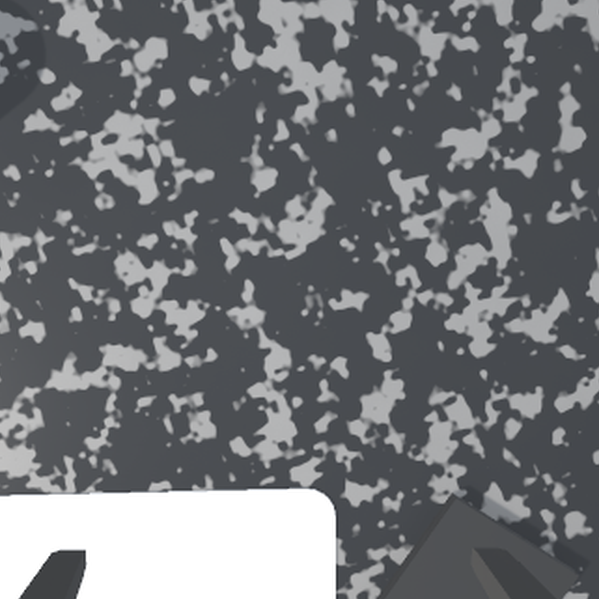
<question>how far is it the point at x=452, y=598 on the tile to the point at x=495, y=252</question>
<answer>14.2cm.</answer>
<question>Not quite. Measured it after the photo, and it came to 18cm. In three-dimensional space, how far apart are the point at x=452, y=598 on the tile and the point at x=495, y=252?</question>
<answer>18cm.</answer>
